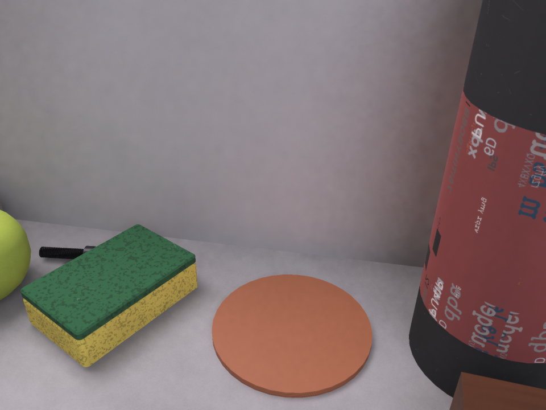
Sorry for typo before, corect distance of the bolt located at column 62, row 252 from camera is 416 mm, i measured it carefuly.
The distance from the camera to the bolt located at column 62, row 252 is 416 mm.
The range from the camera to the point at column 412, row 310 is 382 mm.
